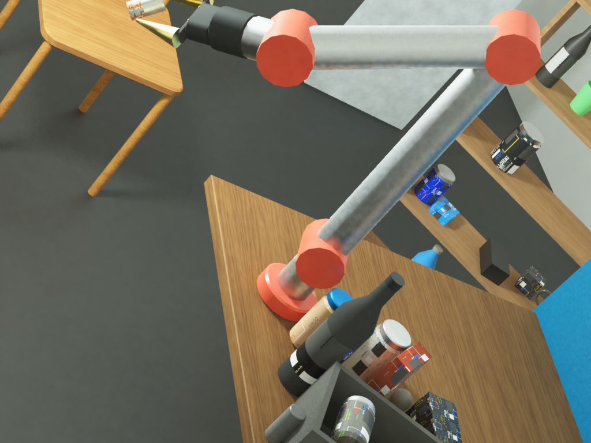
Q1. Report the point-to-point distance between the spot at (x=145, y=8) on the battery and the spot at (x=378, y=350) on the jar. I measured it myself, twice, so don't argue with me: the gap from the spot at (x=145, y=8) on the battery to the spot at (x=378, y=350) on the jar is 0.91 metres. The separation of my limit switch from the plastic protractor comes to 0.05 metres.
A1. You said it's 0.91 metres.

